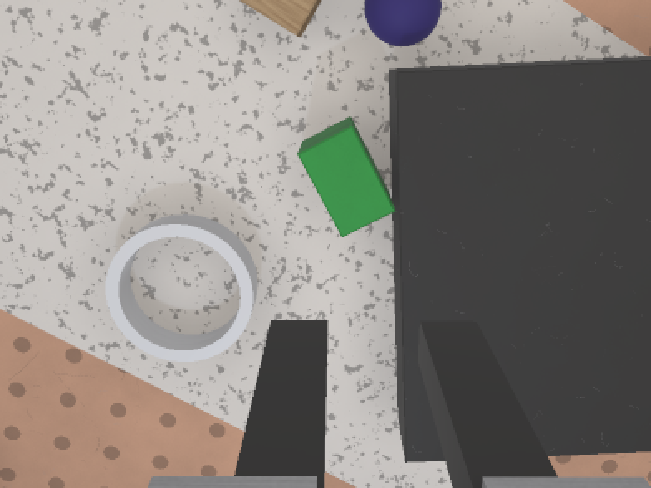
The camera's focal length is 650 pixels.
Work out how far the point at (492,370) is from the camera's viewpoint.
12.9 centimetres
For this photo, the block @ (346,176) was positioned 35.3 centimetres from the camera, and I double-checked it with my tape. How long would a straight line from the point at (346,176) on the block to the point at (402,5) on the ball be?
9.5 centimetres
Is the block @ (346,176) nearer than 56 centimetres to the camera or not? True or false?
True
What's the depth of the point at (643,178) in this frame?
34.7 centimetres
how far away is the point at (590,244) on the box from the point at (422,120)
11.9 centimetres
